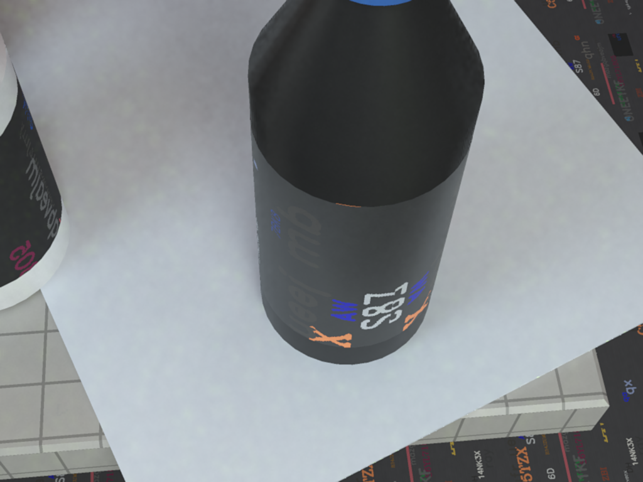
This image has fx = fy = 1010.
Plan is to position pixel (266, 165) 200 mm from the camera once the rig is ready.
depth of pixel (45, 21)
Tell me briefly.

428 mm from the camera.

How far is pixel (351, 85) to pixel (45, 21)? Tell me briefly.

It comes to 236 mm.

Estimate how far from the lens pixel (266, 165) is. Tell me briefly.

That's 271 mm.

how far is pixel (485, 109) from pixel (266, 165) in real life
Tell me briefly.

165 mm

